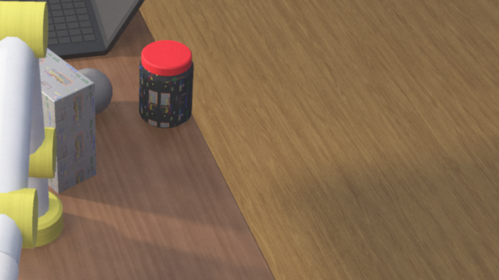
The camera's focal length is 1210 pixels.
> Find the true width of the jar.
0.07 m wide.
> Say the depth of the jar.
The camera is 1.62 m from the jar.
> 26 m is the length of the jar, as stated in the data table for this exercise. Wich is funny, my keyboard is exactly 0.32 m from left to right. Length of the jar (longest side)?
About 0.12 m, going by the photo. Is 26 m a typo?
